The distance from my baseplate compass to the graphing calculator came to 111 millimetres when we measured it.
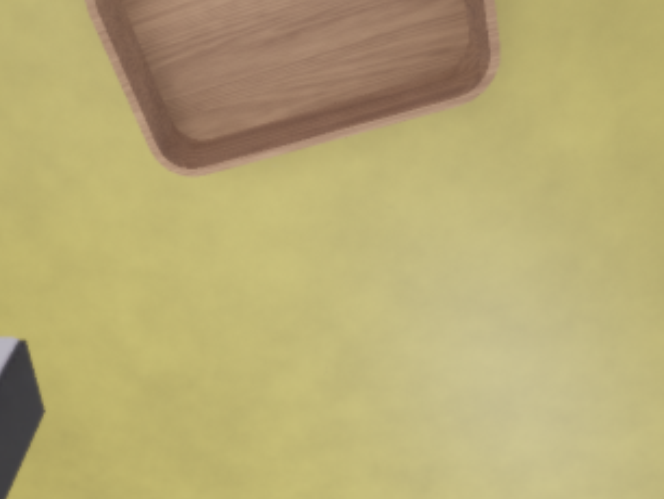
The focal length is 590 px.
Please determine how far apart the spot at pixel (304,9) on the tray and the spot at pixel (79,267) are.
Roughly 239 millimetres
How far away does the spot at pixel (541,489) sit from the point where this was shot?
Roughly 566 millimetres
